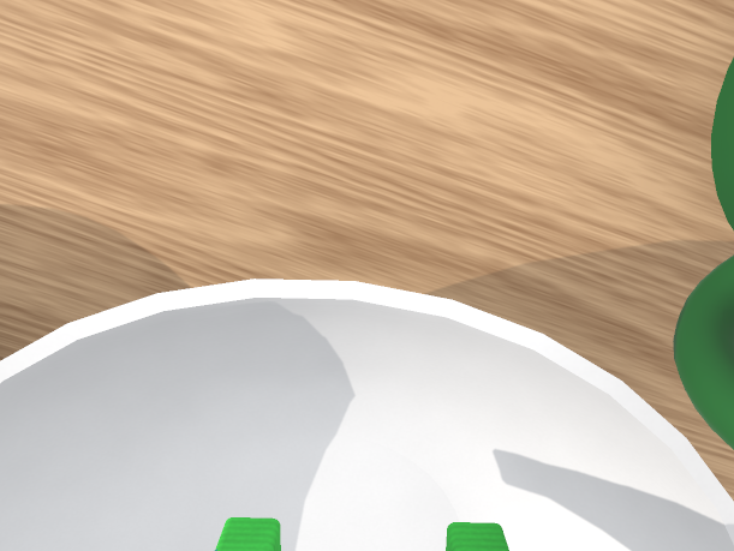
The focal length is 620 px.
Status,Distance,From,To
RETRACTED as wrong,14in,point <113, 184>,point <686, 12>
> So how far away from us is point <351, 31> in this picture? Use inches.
5.1in.
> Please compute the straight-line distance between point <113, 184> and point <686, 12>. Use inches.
5.1in.
